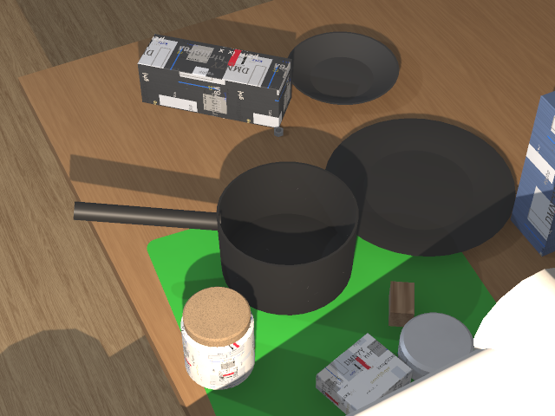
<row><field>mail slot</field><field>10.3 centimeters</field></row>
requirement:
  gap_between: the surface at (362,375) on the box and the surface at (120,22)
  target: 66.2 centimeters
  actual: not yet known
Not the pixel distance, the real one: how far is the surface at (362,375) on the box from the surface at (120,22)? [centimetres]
174.6 cm
